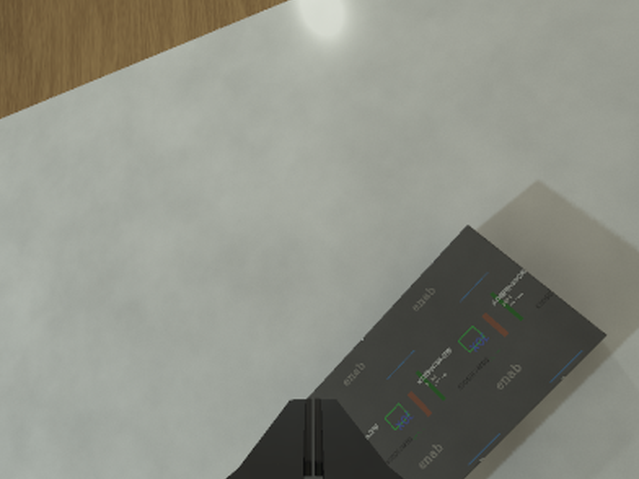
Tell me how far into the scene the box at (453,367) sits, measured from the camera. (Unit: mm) 235
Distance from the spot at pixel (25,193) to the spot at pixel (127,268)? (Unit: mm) 133
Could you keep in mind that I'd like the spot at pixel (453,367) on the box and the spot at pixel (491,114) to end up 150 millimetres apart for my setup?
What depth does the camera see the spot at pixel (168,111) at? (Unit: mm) 366
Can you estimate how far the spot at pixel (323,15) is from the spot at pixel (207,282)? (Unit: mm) 195
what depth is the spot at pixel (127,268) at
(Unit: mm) 349
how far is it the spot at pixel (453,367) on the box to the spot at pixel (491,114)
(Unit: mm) 142
